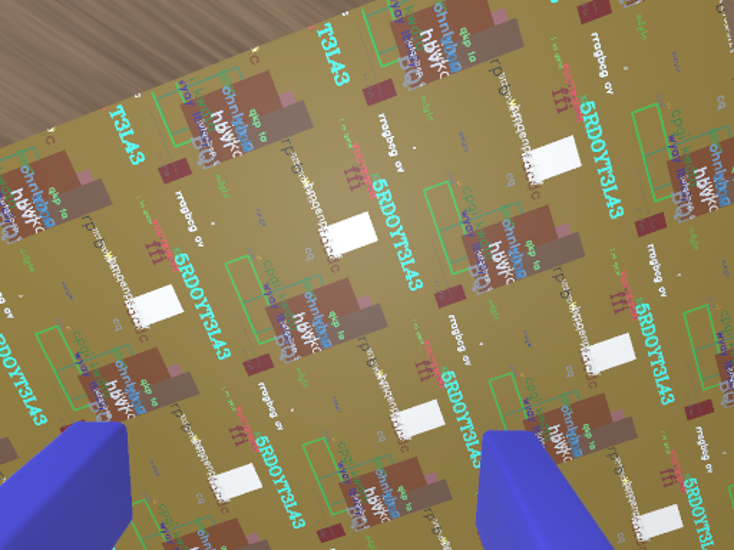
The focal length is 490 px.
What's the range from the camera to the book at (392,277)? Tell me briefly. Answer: The distance from the camera to the book at (392,277) is 11.9 centimetres.
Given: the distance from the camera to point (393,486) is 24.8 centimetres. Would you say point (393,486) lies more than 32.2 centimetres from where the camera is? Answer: No.
